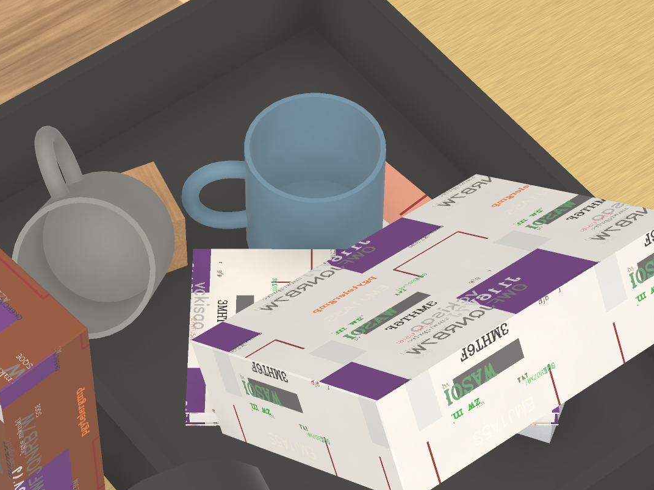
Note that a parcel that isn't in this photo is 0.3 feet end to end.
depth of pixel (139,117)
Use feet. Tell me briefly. I'd estimate 5.2 feet.
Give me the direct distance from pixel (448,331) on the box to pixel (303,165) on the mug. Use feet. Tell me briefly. Just about 1 foot.
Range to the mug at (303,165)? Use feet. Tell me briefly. Approximately 5 feet.
